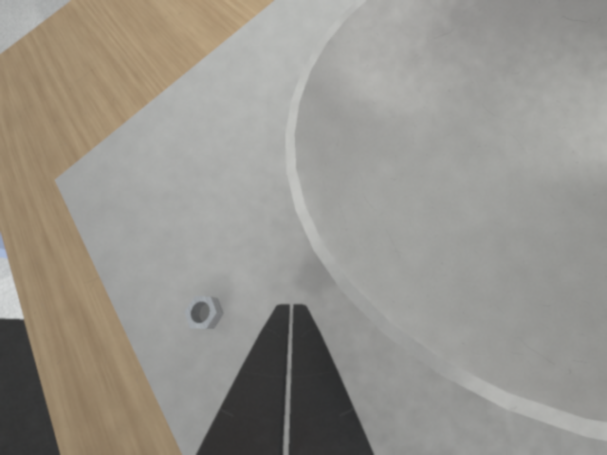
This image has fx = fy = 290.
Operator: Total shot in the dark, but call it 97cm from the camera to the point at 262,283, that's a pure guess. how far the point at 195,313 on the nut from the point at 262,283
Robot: Around 3.1cm, point to point.
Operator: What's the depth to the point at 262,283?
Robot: It's 12.5cm away.
